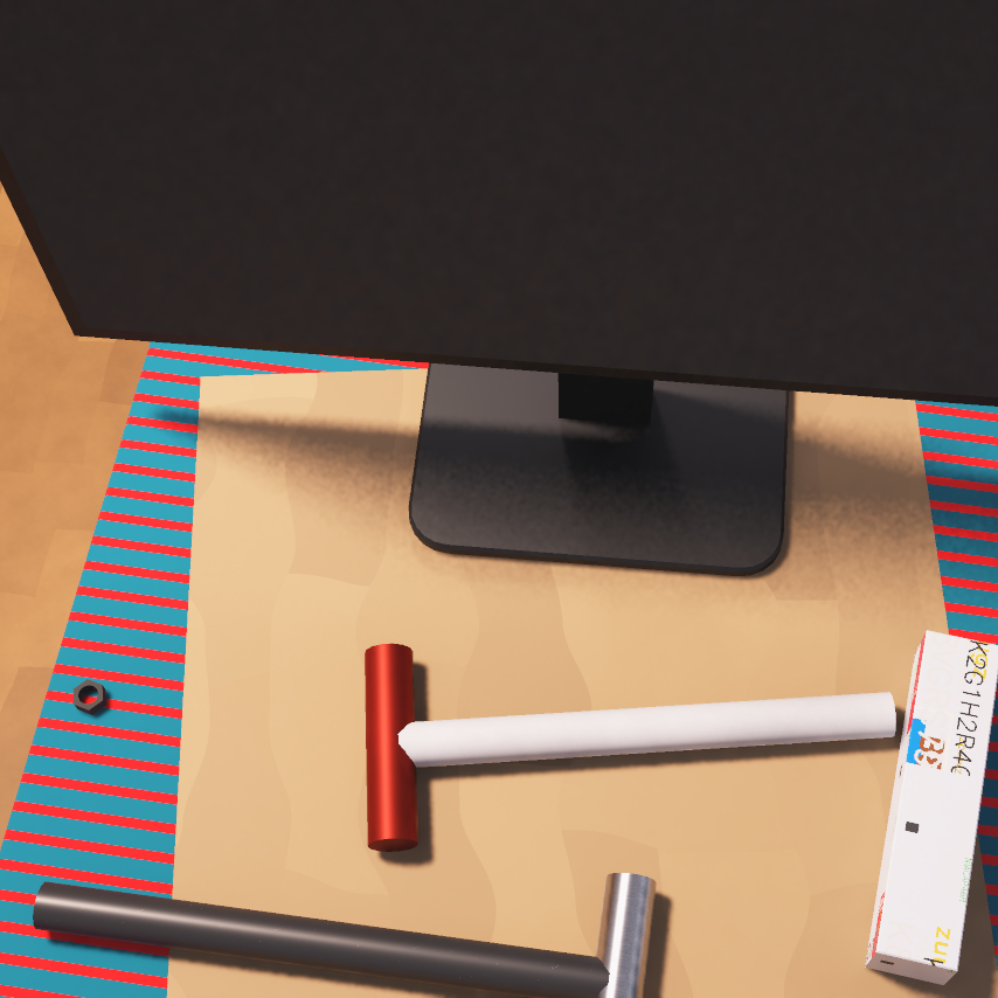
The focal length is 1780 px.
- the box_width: 4.6 cm
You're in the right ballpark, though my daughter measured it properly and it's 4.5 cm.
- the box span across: 4.5 cm
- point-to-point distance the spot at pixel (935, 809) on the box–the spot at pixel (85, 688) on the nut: 46.4 cm
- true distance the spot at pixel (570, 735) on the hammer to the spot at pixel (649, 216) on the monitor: 28.4 cm
